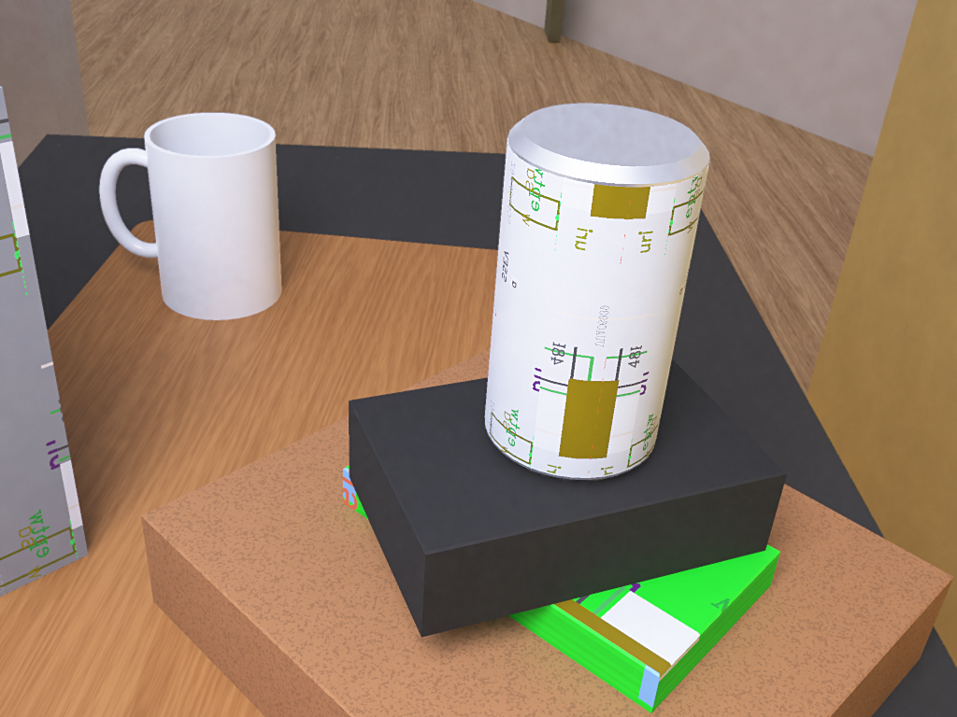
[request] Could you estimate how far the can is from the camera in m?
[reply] About 0.332 m
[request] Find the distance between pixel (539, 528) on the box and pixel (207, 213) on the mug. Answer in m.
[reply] About 0.367 m
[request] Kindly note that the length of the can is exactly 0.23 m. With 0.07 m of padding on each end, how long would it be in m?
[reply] 0.37 m
